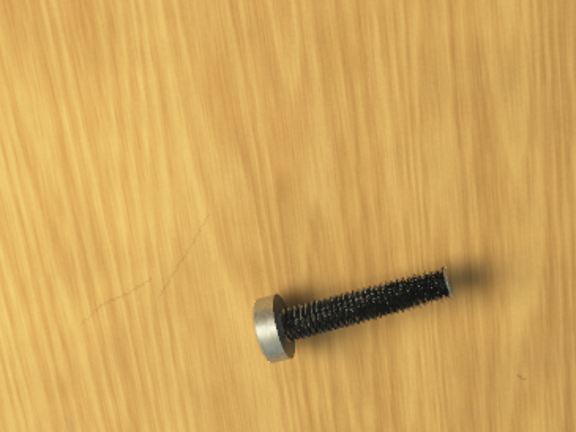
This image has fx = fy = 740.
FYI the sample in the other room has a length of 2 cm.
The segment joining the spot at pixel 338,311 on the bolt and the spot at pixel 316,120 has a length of 5 cm.
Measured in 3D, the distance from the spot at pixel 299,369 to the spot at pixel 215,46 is 10 cm.
